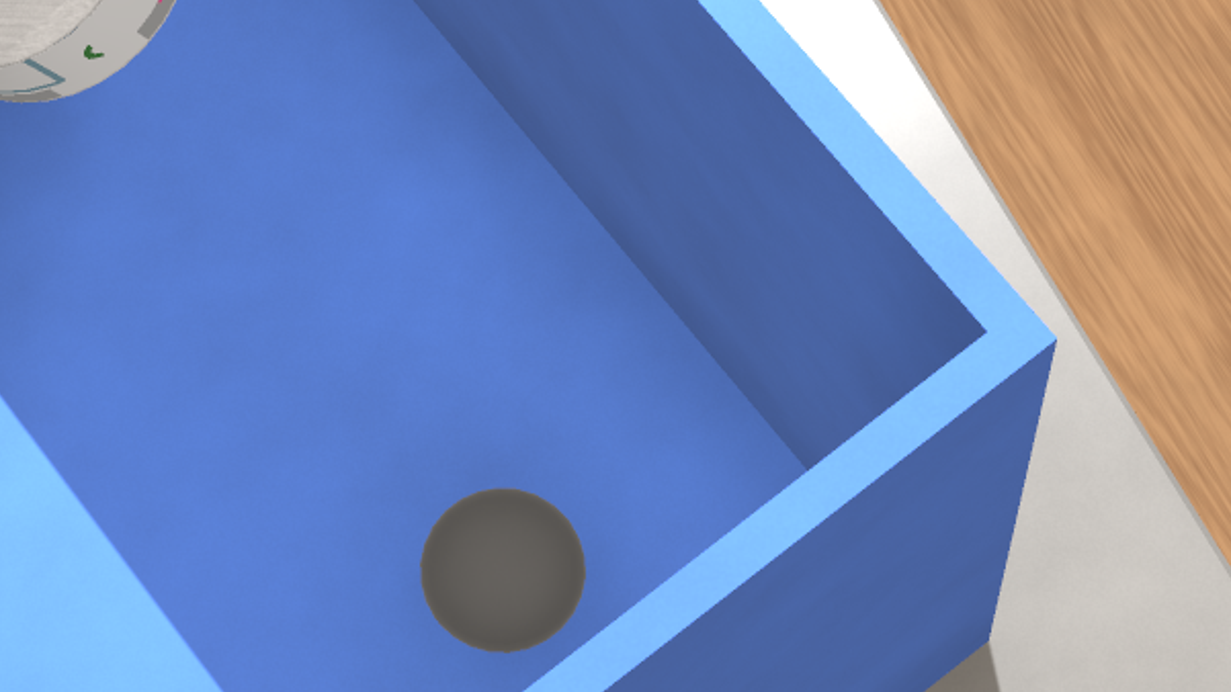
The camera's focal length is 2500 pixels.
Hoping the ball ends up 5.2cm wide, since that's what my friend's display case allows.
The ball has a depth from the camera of 58.4cm.
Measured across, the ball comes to 3.9cm.
